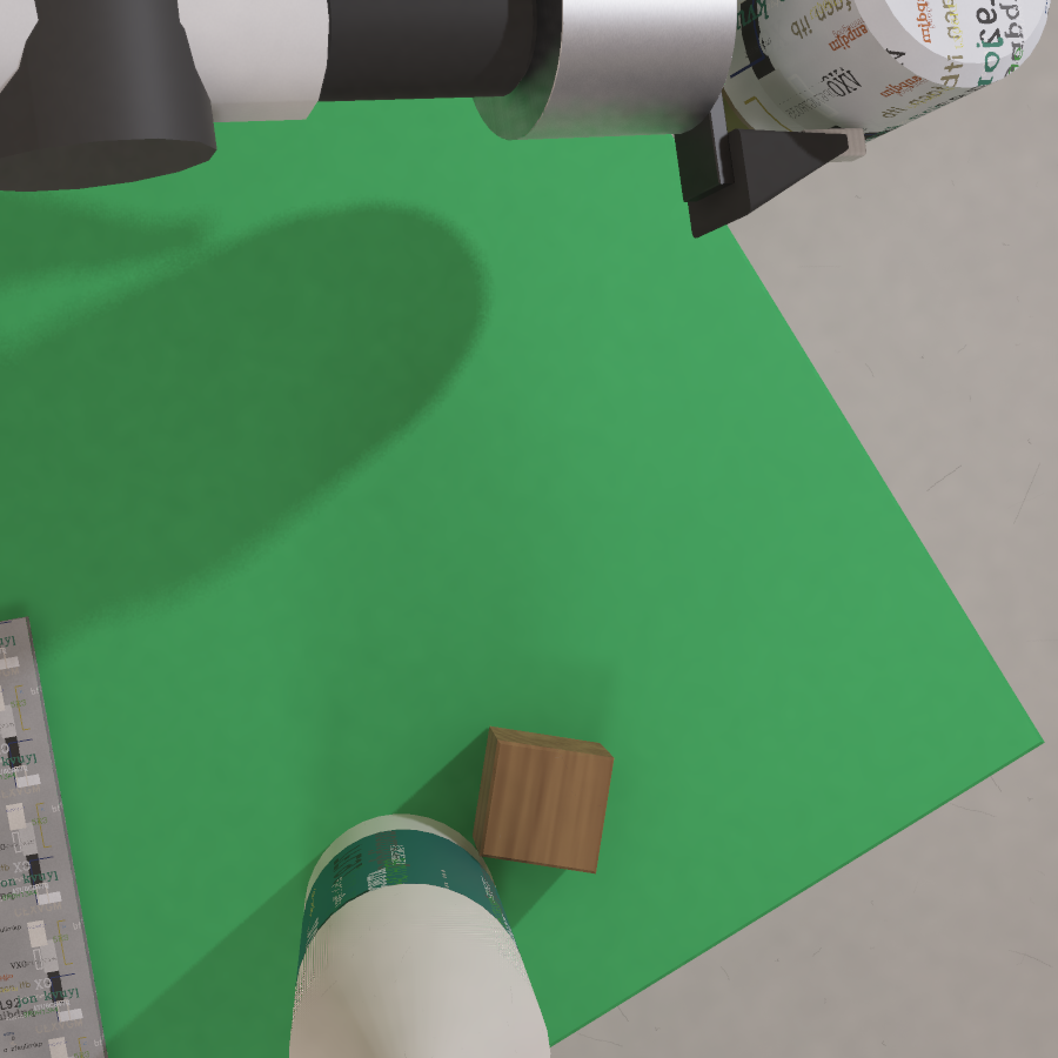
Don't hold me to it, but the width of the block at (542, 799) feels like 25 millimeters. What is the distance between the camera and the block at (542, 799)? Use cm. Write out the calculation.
Real size ≈ 5.4 cm
Edges: (480, 790), (606, 809)
Size in pixels = √((606 - 480)² + (809 - 790)²) = 127 px
Focal length ≈ 1960 px
Distance from the camera = focal length × real size / size in pixels = 1960 × 5.4 / 127 = 83.3 cm
